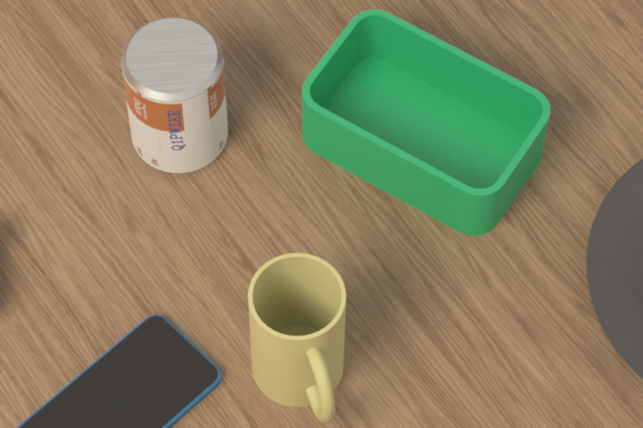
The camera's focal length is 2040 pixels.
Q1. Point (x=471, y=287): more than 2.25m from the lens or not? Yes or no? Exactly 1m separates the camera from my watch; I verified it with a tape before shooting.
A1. no

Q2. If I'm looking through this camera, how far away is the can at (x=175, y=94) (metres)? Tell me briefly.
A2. Close to 1.47m.

